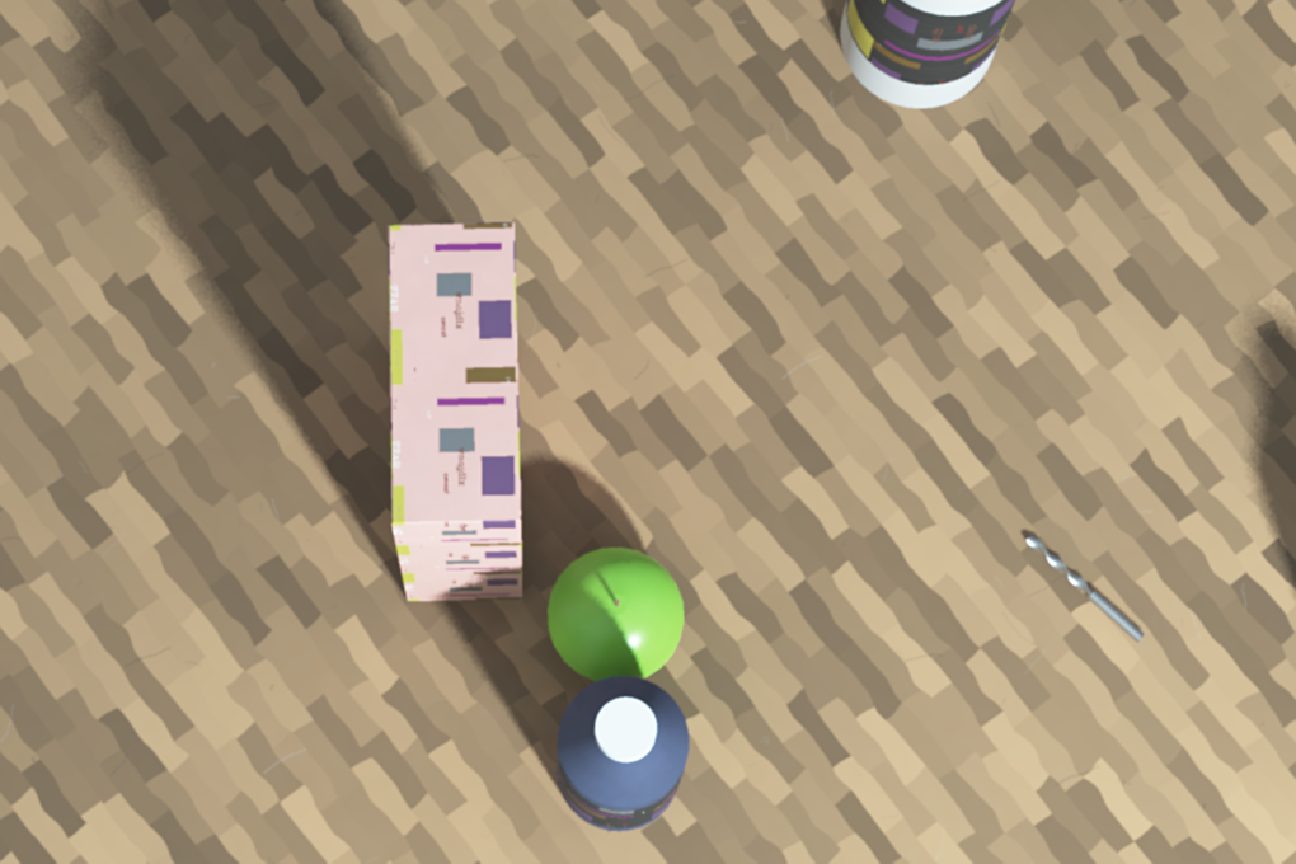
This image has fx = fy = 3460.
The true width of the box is 0.06m.
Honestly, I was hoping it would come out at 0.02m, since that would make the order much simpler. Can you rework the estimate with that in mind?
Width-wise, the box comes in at 0.06m.
